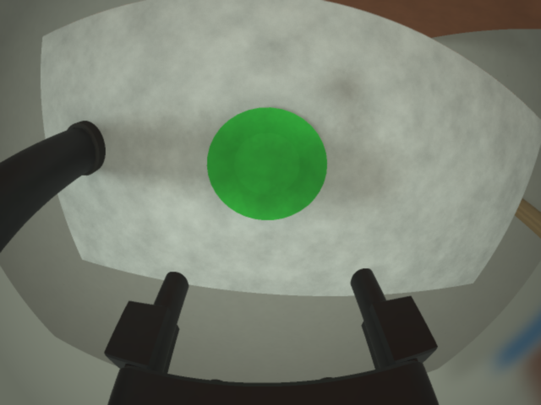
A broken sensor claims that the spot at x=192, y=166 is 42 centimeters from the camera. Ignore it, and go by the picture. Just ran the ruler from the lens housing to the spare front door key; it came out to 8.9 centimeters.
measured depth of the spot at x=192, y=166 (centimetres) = 30.5
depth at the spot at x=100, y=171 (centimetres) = 30.5
